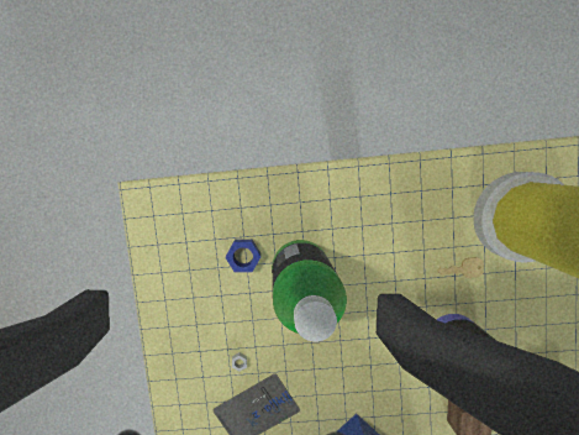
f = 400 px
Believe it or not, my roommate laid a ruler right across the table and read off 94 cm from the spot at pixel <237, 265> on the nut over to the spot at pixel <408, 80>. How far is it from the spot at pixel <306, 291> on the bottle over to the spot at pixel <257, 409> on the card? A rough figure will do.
20 cm
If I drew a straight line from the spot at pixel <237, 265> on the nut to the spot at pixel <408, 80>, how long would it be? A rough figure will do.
94 cm
